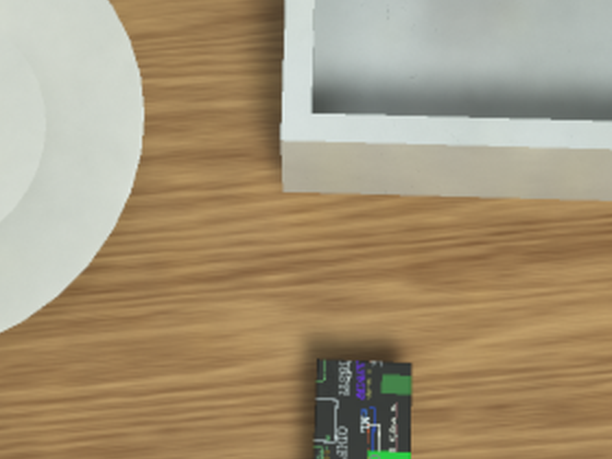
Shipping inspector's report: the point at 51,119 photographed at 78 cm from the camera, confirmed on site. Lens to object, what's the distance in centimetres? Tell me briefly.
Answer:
In camera coordinates, the point at 51,119 has a depth of 78 cm.
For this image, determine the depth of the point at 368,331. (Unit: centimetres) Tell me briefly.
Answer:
The camera sees the point at 368,331 at a depth of 75.6 cm.
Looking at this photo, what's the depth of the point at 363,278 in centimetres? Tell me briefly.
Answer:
The camera sees the point at 363,278 at a depth of 76.3 cm.
